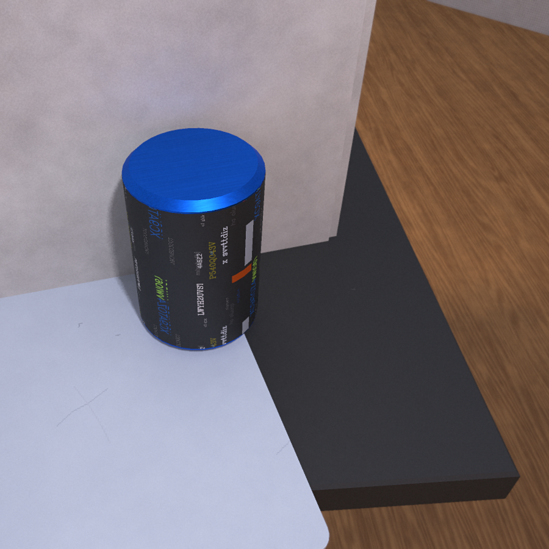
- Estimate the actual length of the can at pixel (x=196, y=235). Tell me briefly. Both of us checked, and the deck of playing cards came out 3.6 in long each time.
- Estimated 5 in.
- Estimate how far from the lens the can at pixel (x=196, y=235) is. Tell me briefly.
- Roughly 11.8 in.
